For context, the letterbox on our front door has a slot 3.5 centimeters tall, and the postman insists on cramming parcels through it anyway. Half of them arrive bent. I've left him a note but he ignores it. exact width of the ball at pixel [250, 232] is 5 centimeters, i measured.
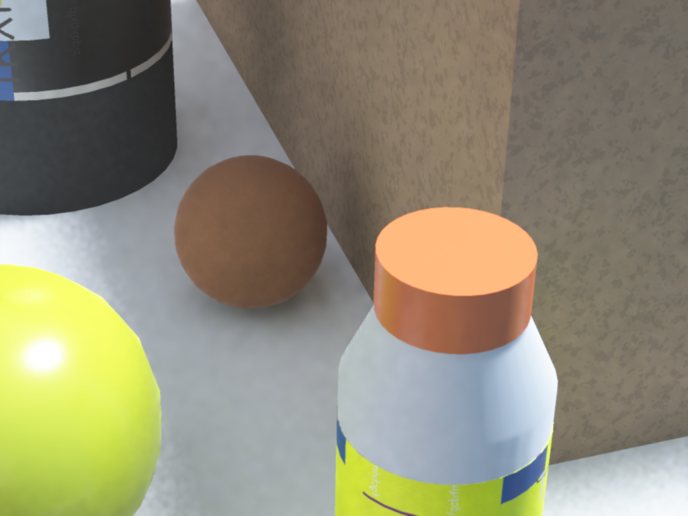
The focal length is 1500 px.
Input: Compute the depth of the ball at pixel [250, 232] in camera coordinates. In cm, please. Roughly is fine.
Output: About 48 centimeters.
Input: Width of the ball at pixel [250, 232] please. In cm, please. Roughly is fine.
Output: 5 centimeters.
